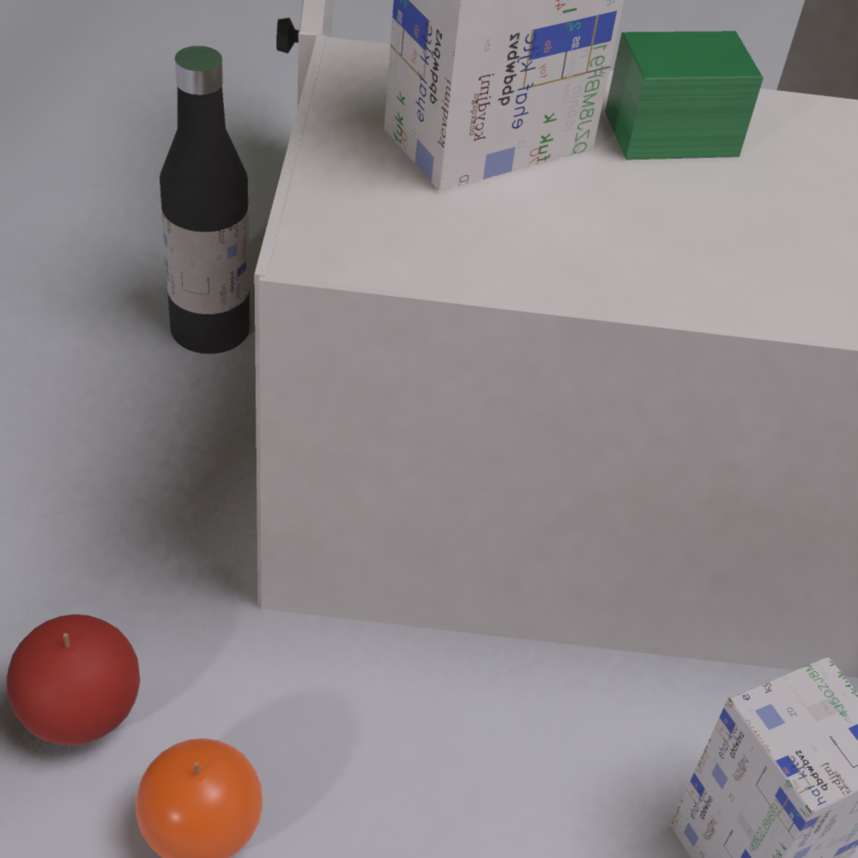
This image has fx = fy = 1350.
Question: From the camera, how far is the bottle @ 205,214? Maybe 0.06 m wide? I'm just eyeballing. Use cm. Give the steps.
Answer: Actual size ≈ 5.8 cm
Opposite edges: (162, 201), (247, 198)
Apparent size = sqrt((247 - 162)^2 + (201 - 198)^2) = 85 px
Distance = focal length * actual size / apparent size = 1350 * 5.8 / 85 = 92.1 cm
